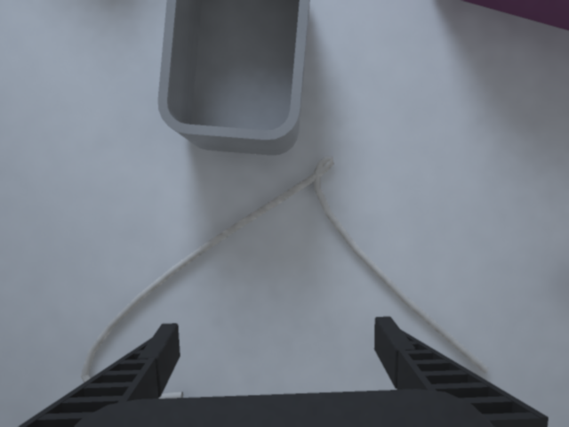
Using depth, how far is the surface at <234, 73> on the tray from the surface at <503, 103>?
0.162 m.
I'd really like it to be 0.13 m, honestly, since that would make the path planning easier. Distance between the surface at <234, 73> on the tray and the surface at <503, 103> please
0.162 m.
